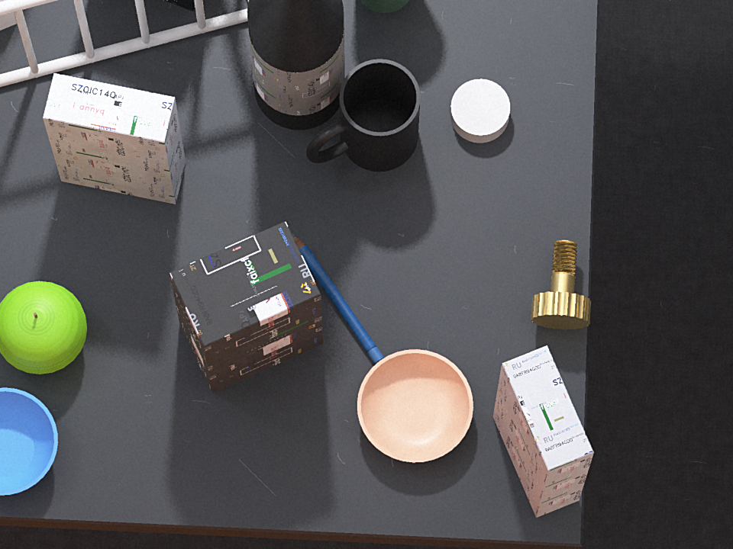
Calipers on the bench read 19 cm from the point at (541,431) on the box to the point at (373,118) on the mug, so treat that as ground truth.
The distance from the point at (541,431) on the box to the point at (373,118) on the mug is 19 cm.
